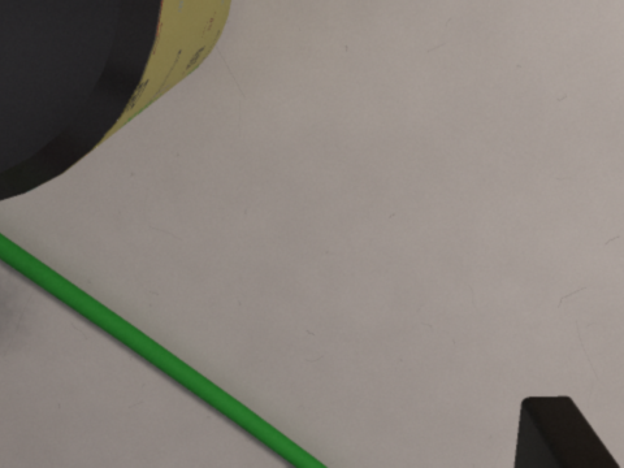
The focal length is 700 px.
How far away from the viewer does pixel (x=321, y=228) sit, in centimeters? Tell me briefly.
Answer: 22.2 cm from the camera.
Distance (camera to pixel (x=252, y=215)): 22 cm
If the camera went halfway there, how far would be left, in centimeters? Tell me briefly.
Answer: It works out to 11 cm.
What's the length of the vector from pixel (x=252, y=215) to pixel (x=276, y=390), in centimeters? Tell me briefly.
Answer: Straight line: 6.4 cm.
